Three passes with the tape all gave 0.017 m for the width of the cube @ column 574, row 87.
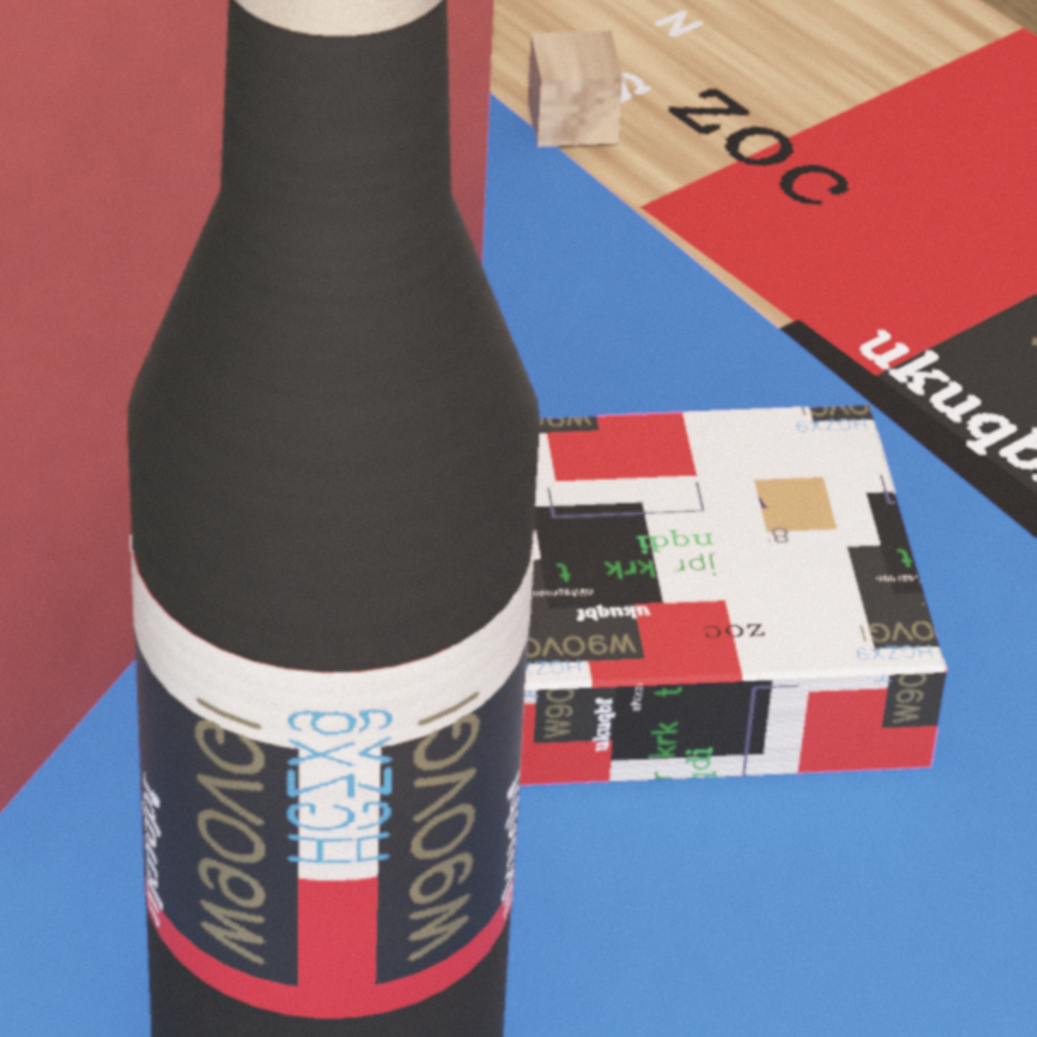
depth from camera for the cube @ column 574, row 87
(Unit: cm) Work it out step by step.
True size ≈ 1.7 cm (given)
Edges: (528, 90), (620, 86)
Apparent size = √((620 − 528)² + (90 − 86)²) = 92 px
Focal length ≈ 3560 px
Distance from the camera = focal length × true size / apparent size = 3560 × 1.7 / 92 = 65.8 cm
